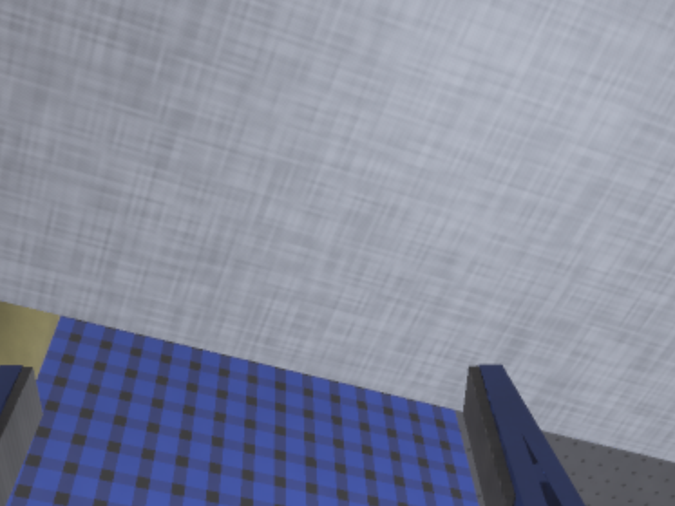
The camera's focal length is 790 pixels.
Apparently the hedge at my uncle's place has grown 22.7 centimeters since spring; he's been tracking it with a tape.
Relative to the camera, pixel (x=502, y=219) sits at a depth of 36.6 centimeters.
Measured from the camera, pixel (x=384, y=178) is 34.9 centimeters away.
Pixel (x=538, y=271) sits 38.4 centimeters from the camera.
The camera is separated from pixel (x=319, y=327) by 39.6 centimeters.
